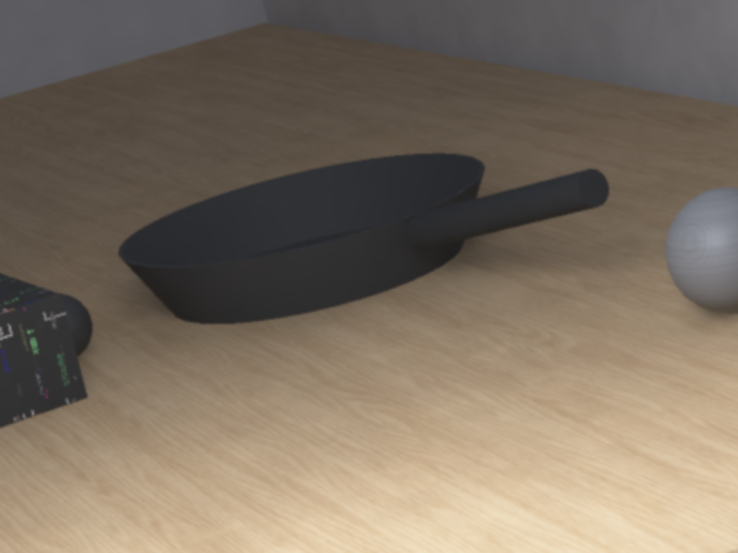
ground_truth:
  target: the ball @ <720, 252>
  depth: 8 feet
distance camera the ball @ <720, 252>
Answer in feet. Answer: 8 feet.
